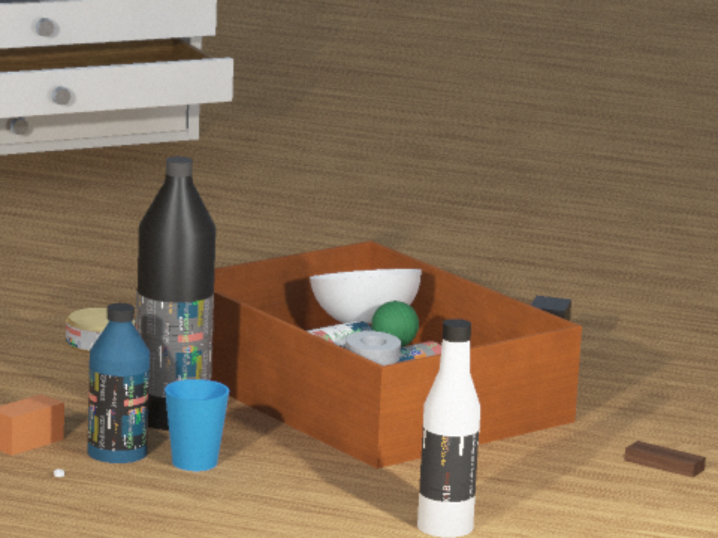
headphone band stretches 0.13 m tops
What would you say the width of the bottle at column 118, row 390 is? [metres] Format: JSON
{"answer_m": 0.07}
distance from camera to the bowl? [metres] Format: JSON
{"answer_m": 3.73}
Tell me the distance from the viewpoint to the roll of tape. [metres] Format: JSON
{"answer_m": 3.64}
